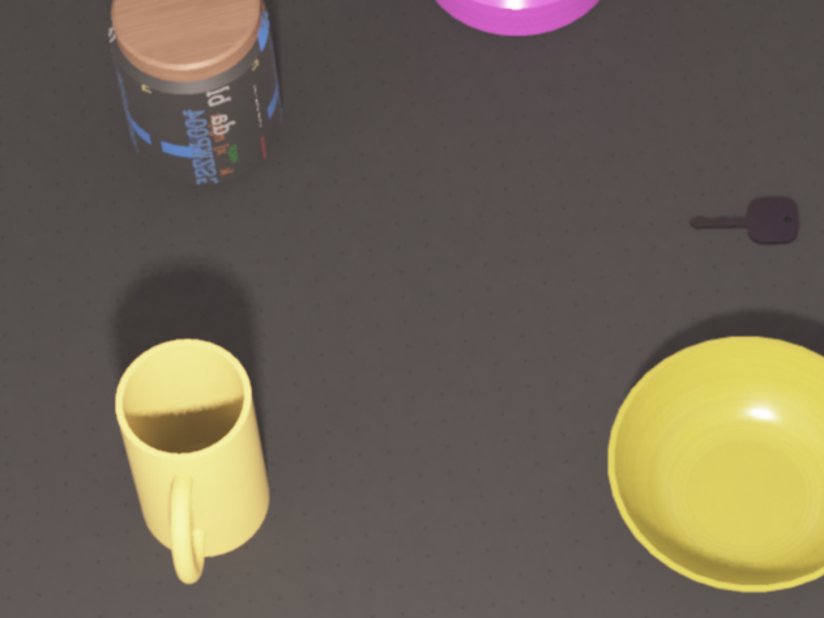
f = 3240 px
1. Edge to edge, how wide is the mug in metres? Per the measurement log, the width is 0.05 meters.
0.05 meters
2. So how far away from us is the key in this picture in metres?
Depth: 1.38 meters.
